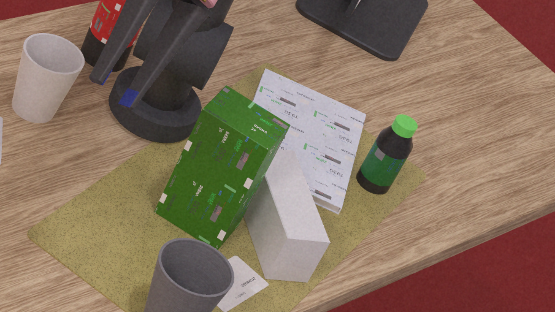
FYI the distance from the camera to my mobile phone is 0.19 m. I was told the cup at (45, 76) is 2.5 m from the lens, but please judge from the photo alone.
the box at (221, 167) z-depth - 1.83 m
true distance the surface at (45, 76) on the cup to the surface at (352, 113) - 0.48 m
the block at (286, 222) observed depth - 1.86 m
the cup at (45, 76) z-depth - 1.88 m
